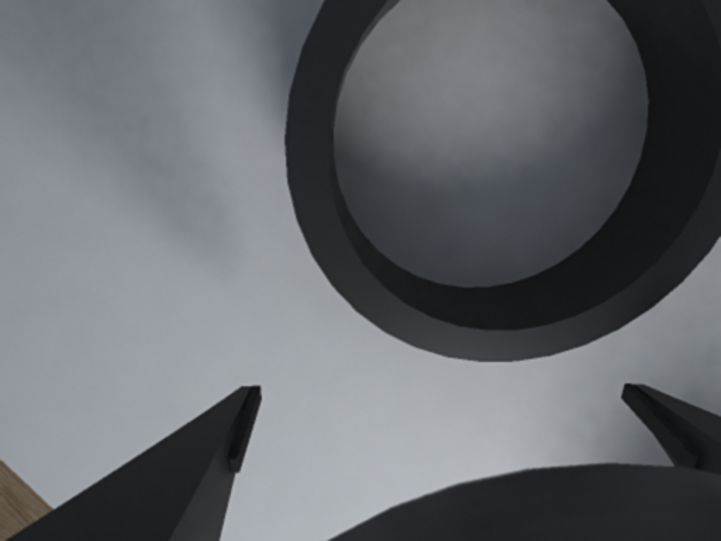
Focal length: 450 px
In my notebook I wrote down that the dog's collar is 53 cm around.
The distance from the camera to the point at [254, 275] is 12.1 cm.
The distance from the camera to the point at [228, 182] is 11.2 cm.
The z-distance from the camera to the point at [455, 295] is 11.7 cm.
